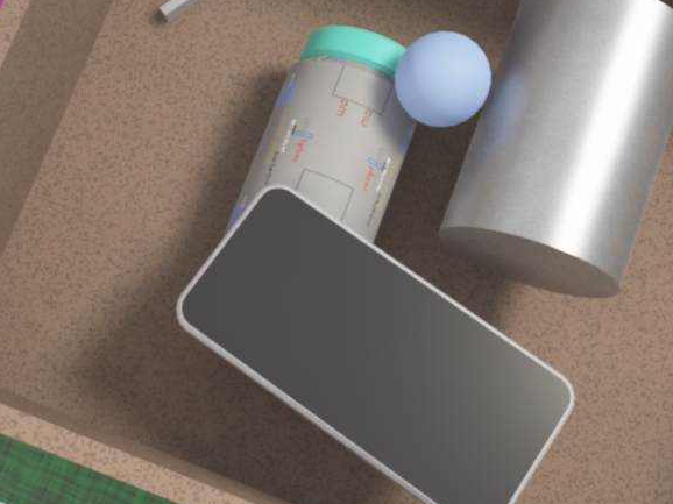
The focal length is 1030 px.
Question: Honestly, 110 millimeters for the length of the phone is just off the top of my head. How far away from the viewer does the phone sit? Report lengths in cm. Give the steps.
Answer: True size ≈ 15.1 cm
Edges: (221, 243), (533, 469)
Size in pixels = √((533 - 221)² + (469 - 243)²) = 385 px
Distance = focal length · true size / size in pixels = 1030 · 15.1 / 385 = 40.4 cm
